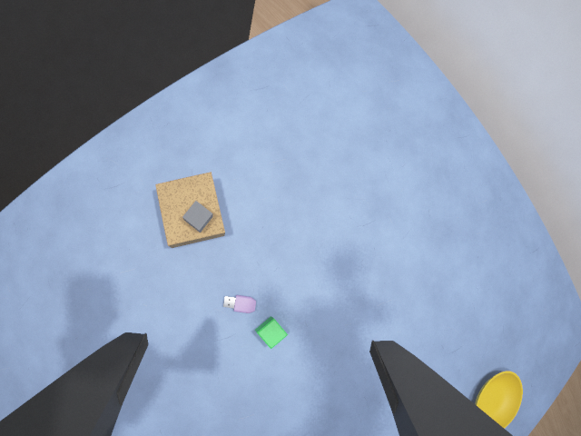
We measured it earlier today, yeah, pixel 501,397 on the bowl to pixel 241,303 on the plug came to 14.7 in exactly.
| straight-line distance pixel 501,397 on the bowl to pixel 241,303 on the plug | 14.7 in. |
